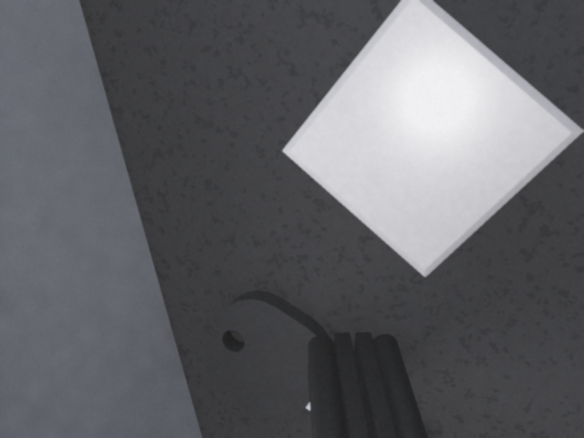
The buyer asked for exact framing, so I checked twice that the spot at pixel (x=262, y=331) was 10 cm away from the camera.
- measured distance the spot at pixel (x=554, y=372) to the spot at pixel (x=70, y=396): 8 cm
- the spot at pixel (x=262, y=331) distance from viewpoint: 10 cm
